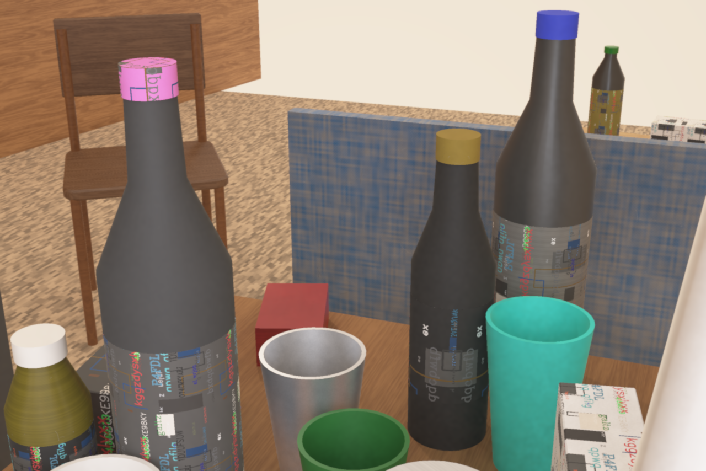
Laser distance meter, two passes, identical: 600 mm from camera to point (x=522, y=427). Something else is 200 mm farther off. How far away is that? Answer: 800 mm
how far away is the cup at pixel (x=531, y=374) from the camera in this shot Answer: roughly 579 mm
